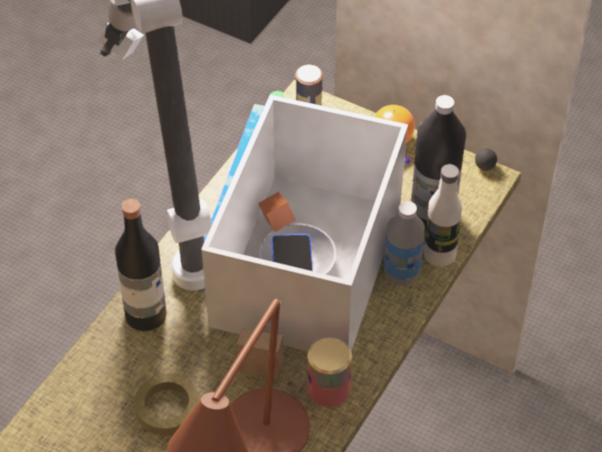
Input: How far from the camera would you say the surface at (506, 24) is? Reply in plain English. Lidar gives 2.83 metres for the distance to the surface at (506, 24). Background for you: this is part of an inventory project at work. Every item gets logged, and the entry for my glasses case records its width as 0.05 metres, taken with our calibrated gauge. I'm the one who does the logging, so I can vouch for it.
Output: It's 2.83 metres.
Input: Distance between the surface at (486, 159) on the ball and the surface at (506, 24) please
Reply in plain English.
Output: It comes to 0.28 metres.
